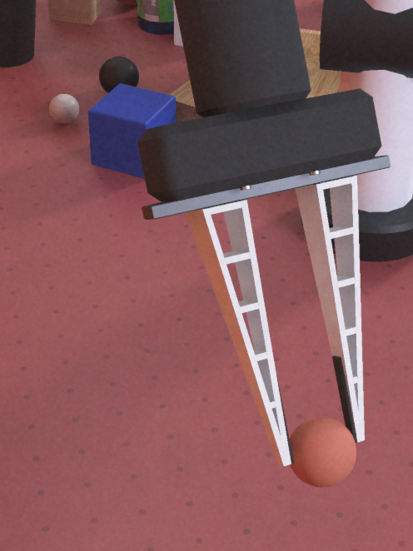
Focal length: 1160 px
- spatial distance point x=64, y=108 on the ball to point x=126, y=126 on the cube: 109 mm
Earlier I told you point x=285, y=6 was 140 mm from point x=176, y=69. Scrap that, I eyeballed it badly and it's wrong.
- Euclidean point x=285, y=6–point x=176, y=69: 726 mm
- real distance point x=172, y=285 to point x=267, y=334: 408 mm
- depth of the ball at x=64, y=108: 1096 mm
